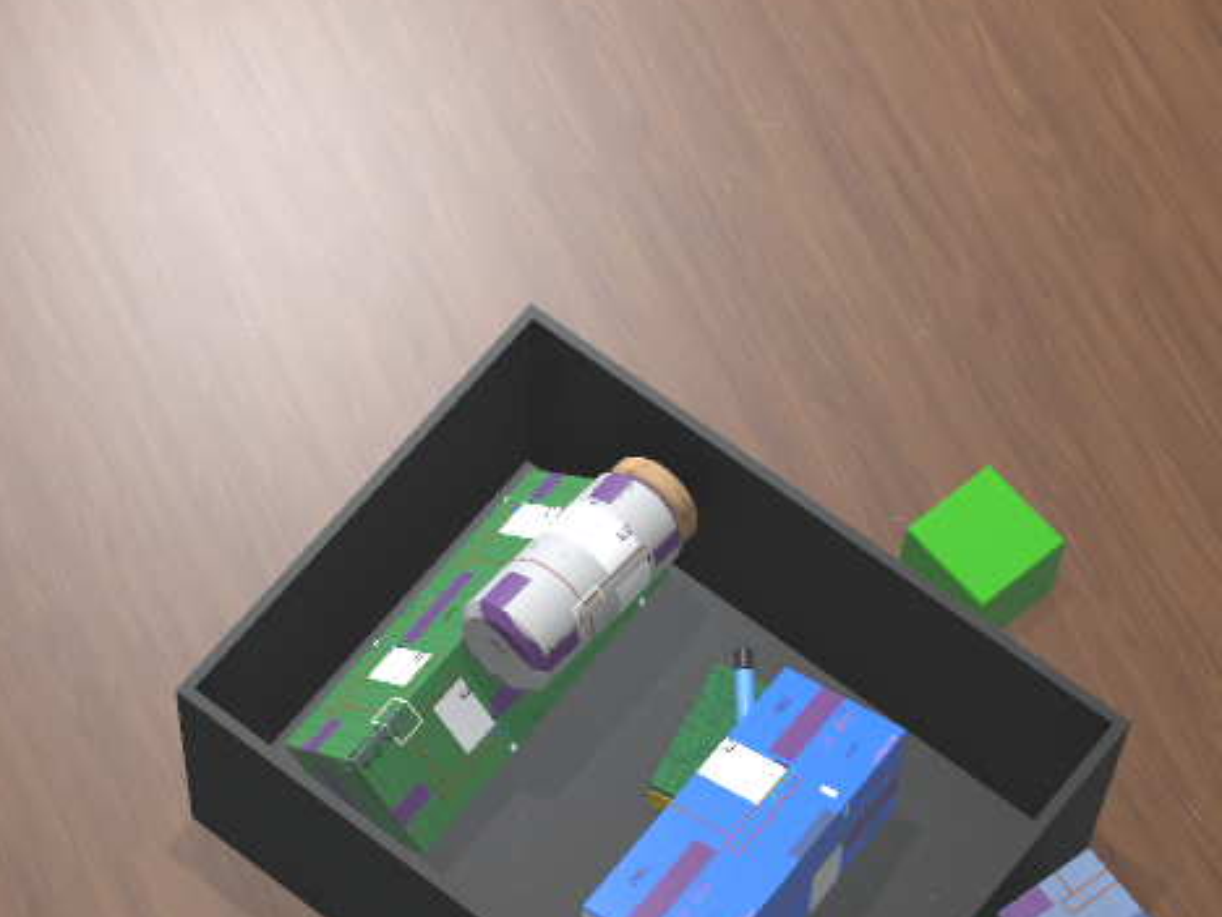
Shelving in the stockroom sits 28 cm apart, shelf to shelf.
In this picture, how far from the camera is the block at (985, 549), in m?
2.44 m
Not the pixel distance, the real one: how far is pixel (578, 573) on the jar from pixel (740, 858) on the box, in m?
0.18 m
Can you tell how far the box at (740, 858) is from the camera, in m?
2.28 m
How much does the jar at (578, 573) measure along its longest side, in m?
0.15 m
